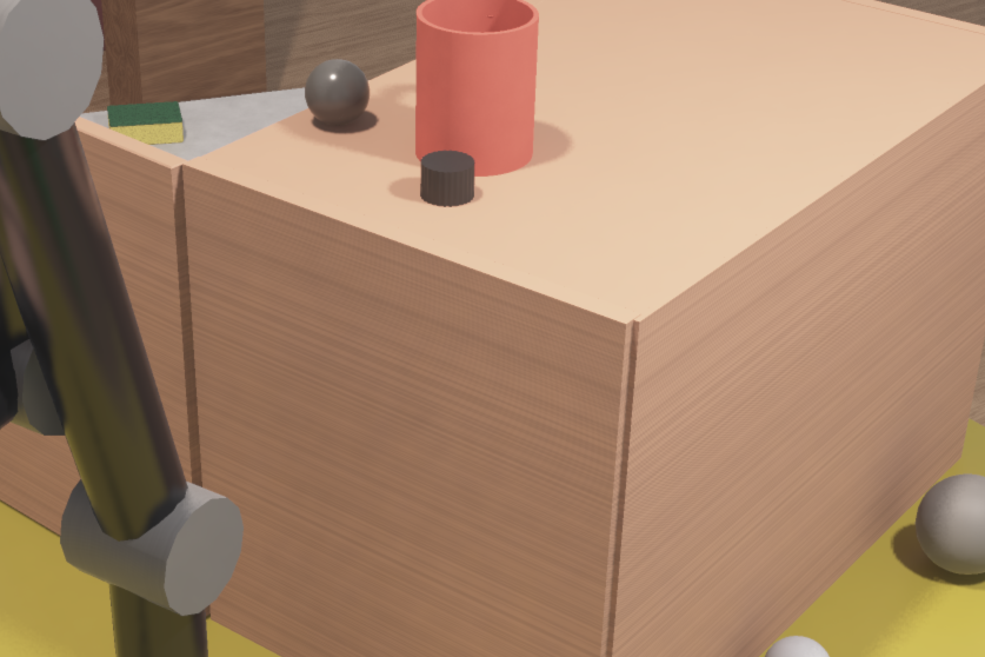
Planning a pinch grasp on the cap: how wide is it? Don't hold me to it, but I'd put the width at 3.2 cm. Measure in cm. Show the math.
Depth ≈ 106.0 cm
Opposite edges: (420, 178), (473, 178)
Size in the image = 473 − 420 = 53 px
Focal length ≈ 1890 px
Real size = depth × size in the image ÷ focal length = 106.0 × 53 ÷ 1890 = 3.0 cm
